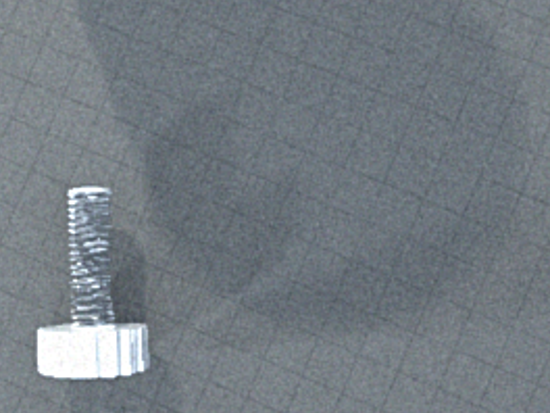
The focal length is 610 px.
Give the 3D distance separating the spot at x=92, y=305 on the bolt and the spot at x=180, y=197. 35 millimetres
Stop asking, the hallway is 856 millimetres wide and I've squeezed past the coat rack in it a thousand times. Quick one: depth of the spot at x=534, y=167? 159 millimetres
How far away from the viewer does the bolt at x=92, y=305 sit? 125 millimetres
